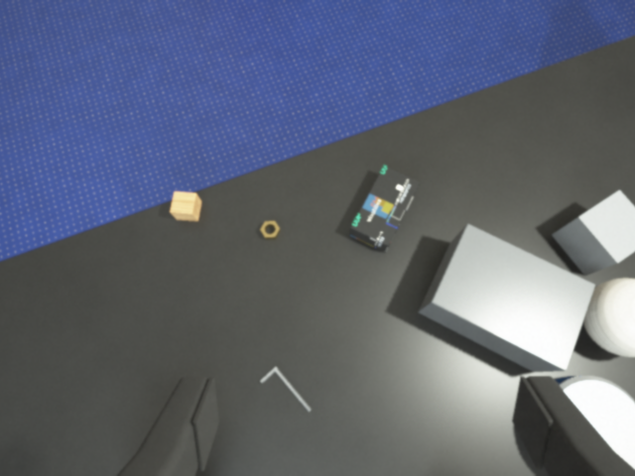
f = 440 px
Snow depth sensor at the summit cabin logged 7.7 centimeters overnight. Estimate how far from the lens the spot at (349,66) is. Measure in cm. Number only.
146.1
